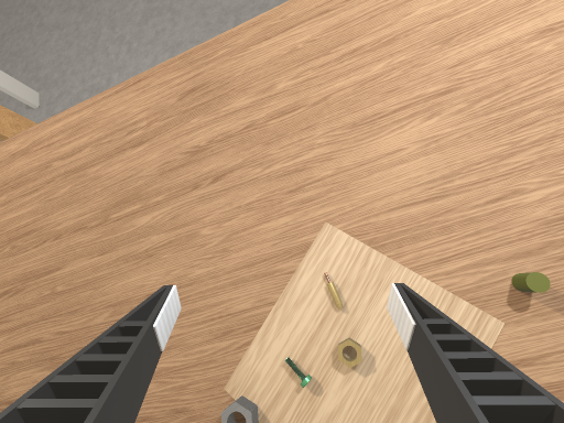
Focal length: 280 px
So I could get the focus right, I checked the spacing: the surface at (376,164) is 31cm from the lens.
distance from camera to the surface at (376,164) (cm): 31
